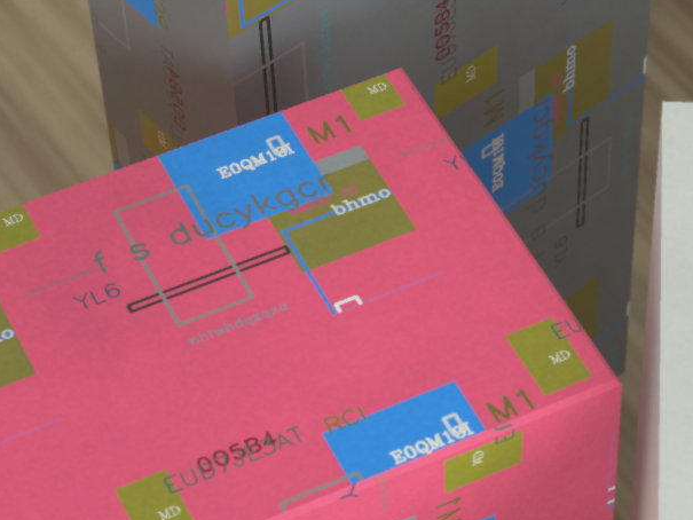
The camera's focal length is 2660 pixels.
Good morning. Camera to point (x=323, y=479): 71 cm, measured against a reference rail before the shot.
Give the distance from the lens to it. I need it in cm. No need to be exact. 71 cm
